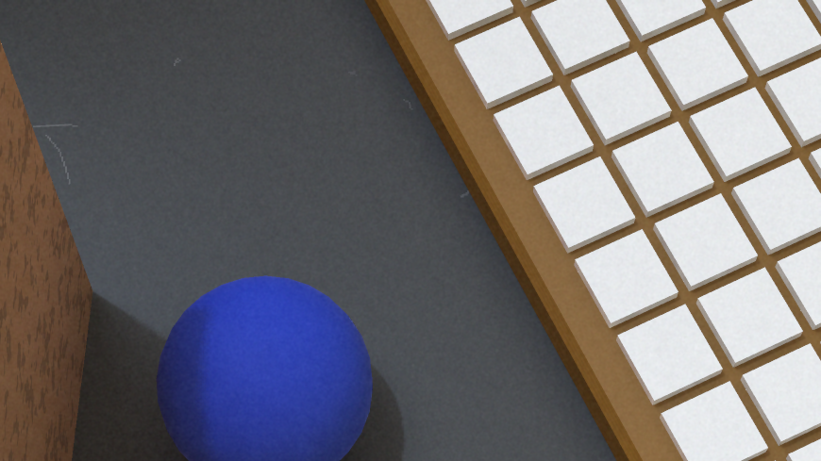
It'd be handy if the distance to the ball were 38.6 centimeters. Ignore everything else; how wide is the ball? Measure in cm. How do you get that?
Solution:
Distance from the camera ~ 41.5 cm
Opposite edges: (188, 459), (340, 307)
Span in pixels = sqrt((340 - 188)**2 + (459 - 307)**2) = 215 px
Focal length ~ 2080 px
True span = distance from the camera * span in pixels / focal length = 41.5 * 215 / 2080 = 4.3 cm
